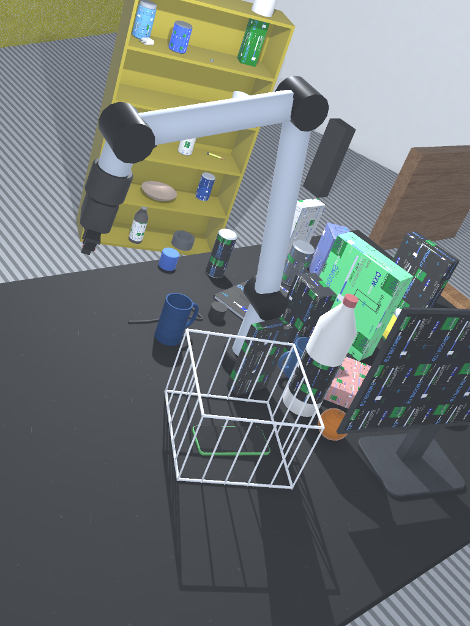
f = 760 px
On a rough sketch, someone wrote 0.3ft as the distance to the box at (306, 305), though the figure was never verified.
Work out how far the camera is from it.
about 6ft

